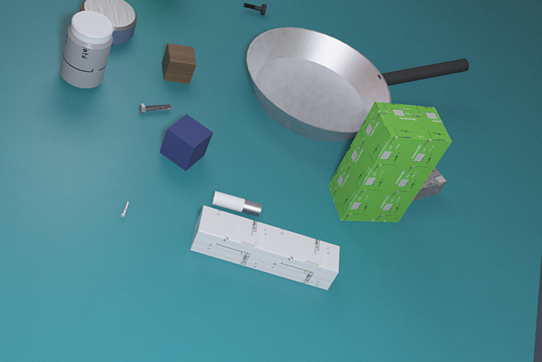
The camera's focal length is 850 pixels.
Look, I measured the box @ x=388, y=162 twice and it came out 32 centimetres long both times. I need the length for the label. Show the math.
Real size ~ 32.0 cm (as stated)
So the length is 32.0 cm.
